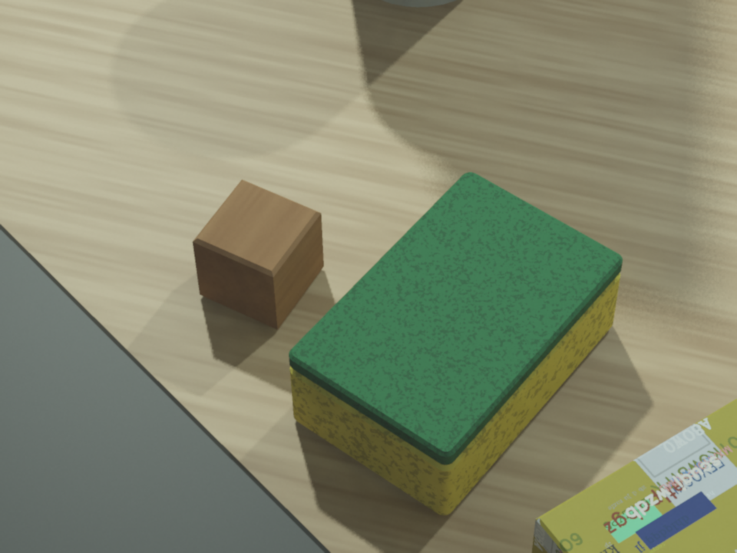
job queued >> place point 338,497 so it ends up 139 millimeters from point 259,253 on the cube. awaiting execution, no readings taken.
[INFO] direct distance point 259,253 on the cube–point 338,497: 75 millimeters.
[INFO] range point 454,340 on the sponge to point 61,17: 213 millimeters.
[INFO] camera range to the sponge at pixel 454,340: 514 millimeters.
